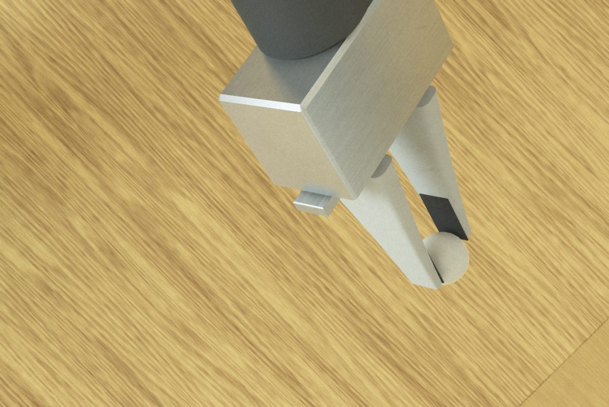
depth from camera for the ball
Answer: 52.1 cm
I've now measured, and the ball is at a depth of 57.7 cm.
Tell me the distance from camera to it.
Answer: 57.7 cm
